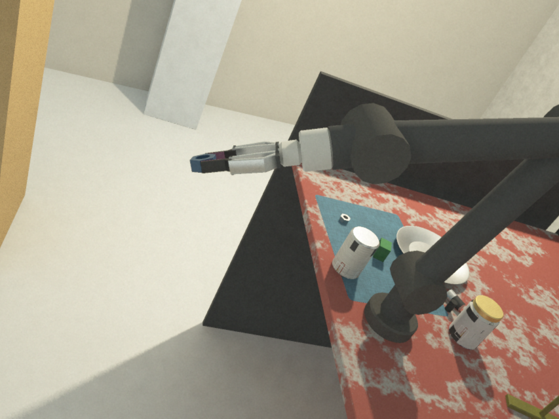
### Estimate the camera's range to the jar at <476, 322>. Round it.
about 117 cm

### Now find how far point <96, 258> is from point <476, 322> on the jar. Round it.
about 164 cm

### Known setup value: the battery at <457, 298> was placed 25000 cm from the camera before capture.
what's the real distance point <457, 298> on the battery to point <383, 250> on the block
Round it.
about 22 cm

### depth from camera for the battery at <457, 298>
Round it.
I think there's been a mix-up: it looks like 132 cm, not 25000 cm.

